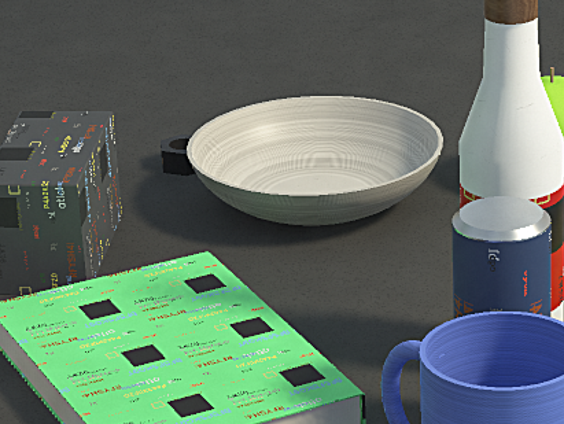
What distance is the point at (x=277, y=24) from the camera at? 6.3 feet.
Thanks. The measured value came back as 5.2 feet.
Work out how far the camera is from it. 5.2 feet.
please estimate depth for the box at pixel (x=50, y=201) 3.9 feet.
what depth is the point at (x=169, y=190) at 4.4 feet.
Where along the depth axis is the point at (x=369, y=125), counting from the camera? 4.4 feet.
